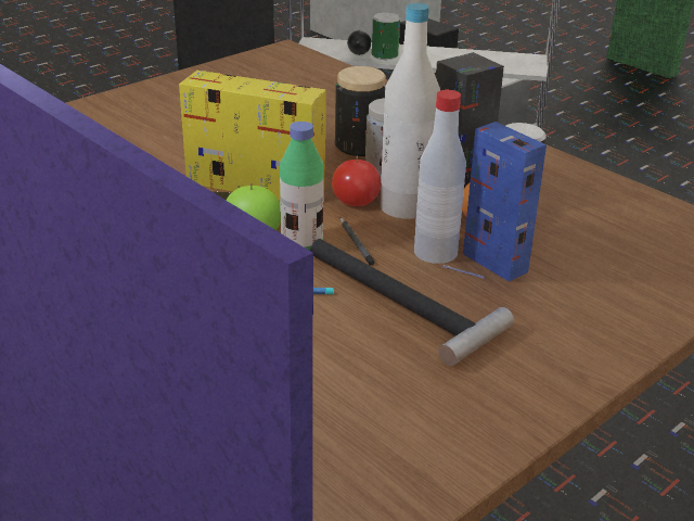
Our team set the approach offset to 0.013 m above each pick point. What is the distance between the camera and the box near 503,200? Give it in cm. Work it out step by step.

Physical span ≈ 9.2 cm
Edge pixels: (469, 197), (536, 206)
Span in pixels = √((536 - 469)² + (206 - 197)²) = 68 px
Focal length ≈ 960 px
Distance = focal length × physical span / span in pixels = 960 × 9.2 / 68 = 129.9 cm
